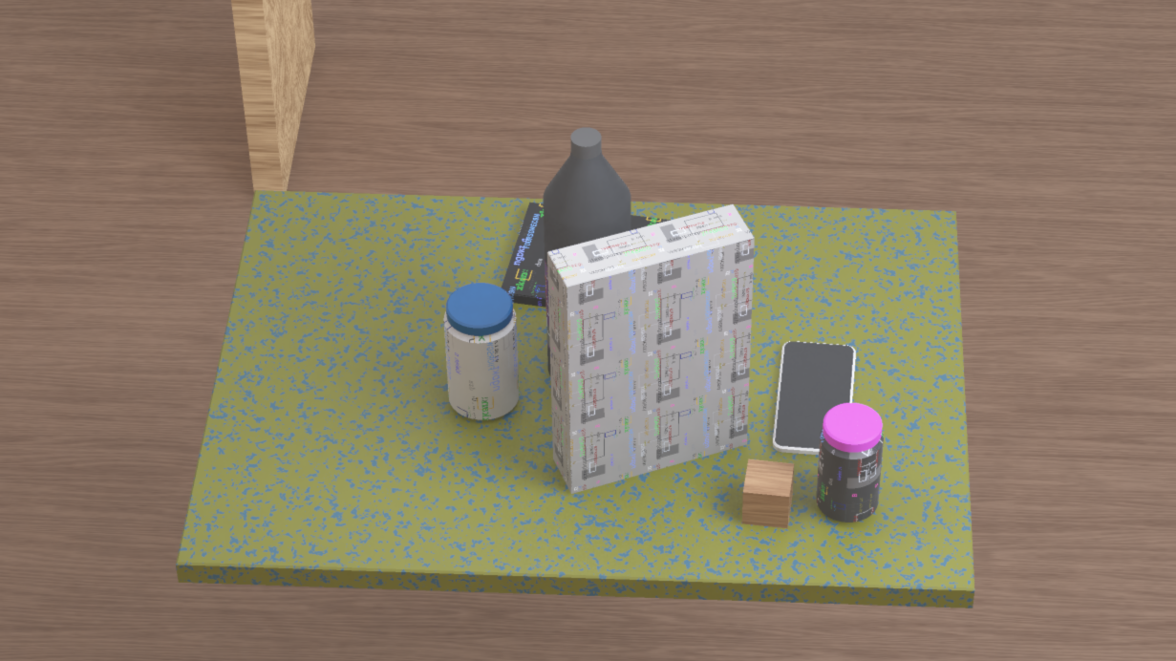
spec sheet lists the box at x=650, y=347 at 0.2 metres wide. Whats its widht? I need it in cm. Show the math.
Actual size ≈ 20.0 cm (your figure)
Answer: 20.0 cm
